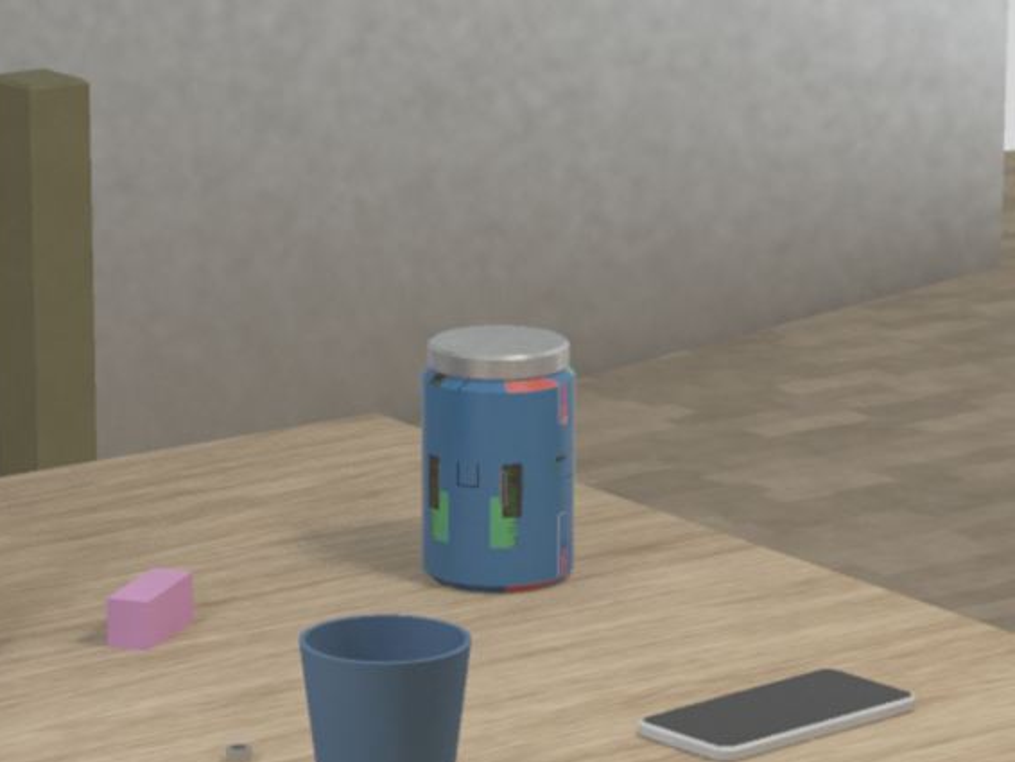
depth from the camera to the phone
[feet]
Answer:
about 8.5 ft
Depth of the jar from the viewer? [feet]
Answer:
about 9.2 ft
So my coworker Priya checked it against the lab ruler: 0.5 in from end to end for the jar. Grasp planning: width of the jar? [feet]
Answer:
about 0.3 ft
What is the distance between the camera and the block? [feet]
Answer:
about 8.9 ft
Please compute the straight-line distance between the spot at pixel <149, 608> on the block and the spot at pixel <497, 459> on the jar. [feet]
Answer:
about 0.7 ft
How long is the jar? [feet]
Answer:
Roughly 0.5 ft. The 0.5 in figure must have the wrong number or unit.
